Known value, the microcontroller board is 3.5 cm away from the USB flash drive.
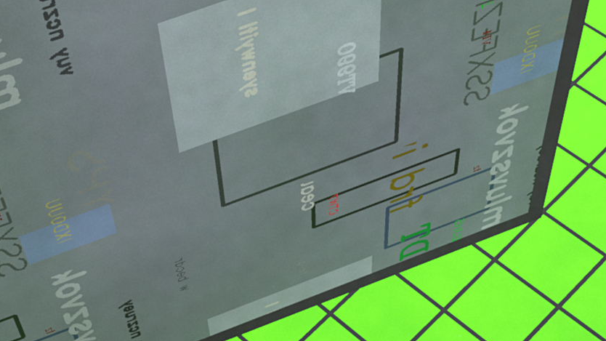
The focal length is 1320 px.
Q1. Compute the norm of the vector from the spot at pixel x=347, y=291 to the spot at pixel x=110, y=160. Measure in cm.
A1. 18.8

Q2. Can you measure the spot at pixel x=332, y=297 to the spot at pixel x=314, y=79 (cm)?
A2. 16.6

